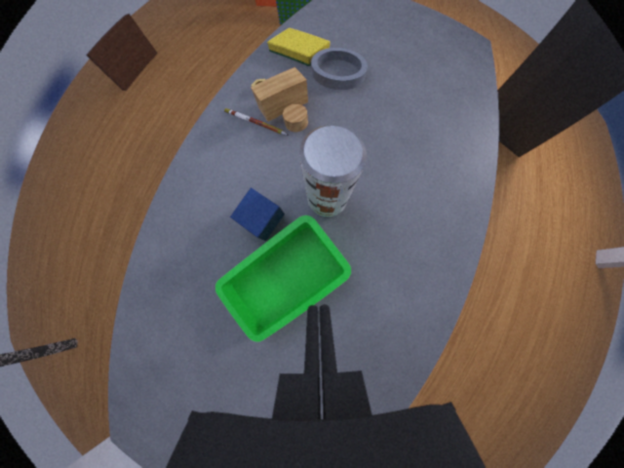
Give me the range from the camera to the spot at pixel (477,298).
943 millimetres.
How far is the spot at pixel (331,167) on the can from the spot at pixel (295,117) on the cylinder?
172 millimetres.
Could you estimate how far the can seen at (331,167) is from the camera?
161 millimetres.
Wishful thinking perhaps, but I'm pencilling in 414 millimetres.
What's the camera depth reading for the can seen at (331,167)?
161 millimetres.
